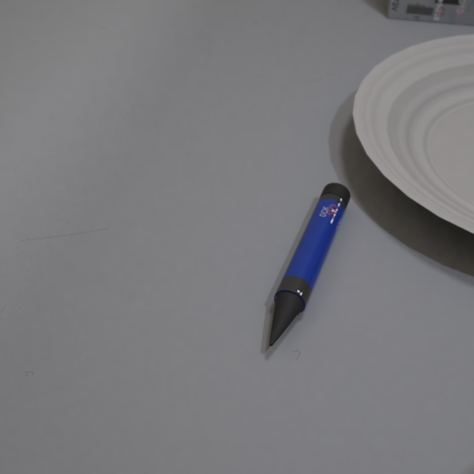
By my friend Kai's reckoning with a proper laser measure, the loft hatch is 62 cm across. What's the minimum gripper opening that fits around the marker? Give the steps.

Depth: about 30.5 cm
Endpoints: (291, 258), (320, 271)
Size in pixels = sqrt((320 - 291)^2 + (271 - 258)^2) = 32 px
Focal length: about 700 px
Physical size = depth * size in pixels / focal length = 30.5 * 32 / 700 = 1.4 cm
